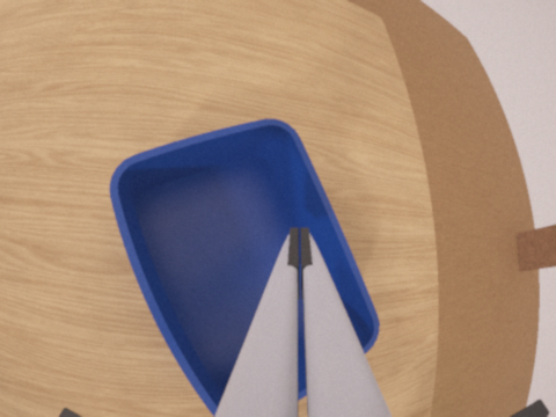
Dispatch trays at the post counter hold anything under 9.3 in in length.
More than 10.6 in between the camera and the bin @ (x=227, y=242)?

nope

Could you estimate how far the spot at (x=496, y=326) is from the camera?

63.5 in

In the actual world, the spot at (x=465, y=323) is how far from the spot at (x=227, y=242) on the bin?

83.8 in

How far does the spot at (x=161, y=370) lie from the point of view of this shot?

5.9 in

